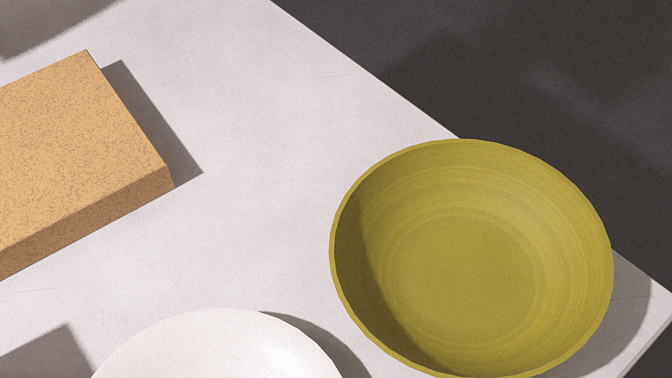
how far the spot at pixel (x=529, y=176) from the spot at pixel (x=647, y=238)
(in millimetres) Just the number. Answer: 1056
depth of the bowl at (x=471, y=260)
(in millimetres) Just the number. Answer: 441
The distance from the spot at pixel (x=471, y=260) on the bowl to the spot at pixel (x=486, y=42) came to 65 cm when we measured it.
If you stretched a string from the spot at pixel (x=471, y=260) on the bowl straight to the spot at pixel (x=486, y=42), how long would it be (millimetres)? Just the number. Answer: 650
